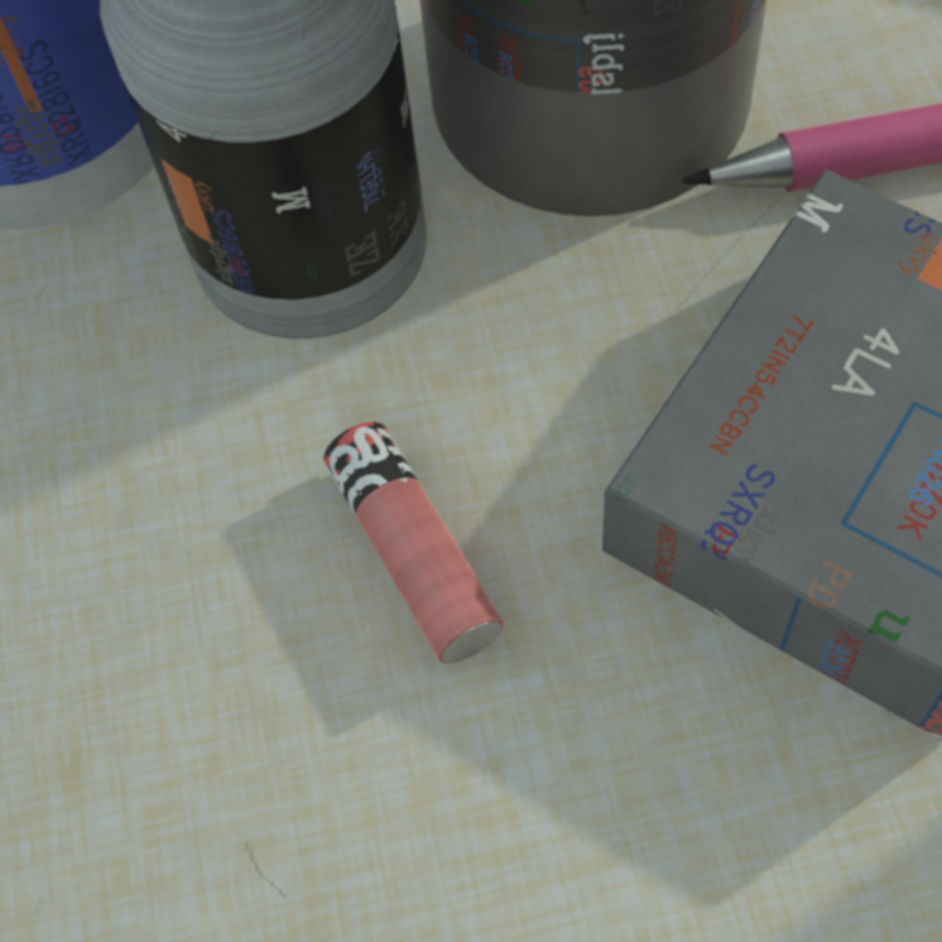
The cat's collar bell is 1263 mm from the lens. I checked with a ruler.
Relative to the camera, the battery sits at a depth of 285 mm.
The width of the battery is 14 mm.
